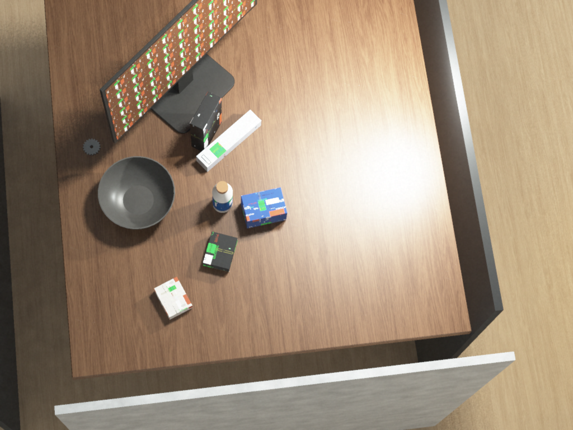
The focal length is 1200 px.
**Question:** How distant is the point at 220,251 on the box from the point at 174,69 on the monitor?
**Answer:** 0.48 metres

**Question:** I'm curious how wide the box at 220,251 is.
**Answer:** 0.07 metres

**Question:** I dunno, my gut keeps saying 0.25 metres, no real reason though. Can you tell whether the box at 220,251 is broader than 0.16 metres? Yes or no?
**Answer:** no

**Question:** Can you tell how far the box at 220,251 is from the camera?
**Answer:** 3.08 metres

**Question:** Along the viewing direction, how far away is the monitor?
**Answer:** 3.03 metres

